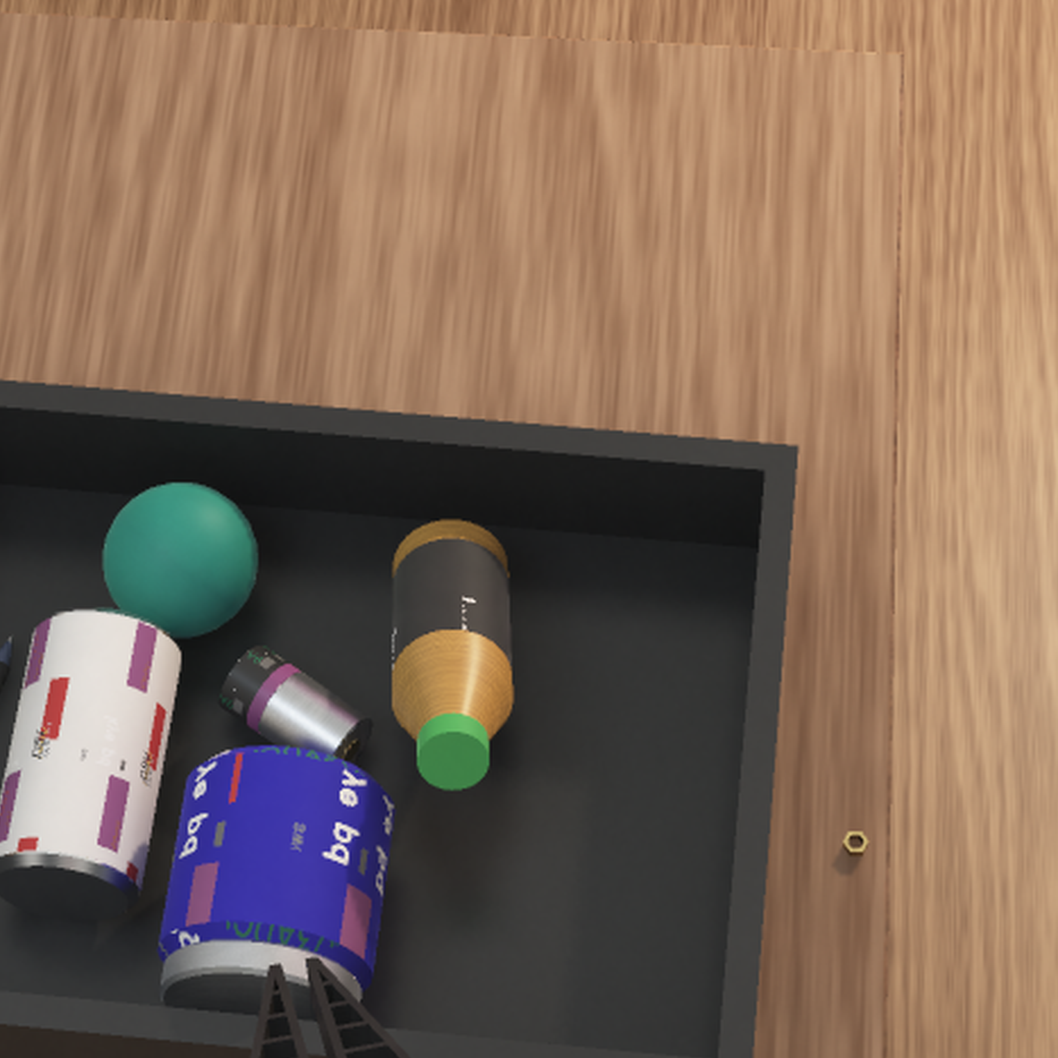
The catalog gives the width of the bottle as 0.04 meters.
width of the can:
0.05 meters
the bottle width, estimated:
0.04 meters
